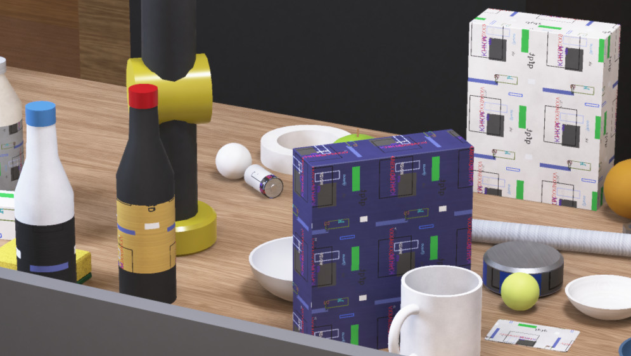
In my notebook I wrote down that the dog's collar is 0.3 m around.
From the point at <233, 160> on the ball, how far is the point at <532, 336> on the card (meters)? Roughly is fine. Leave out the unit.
0.5
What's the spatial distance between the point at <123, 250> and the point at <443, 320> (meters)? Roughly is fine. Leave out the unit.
0.4
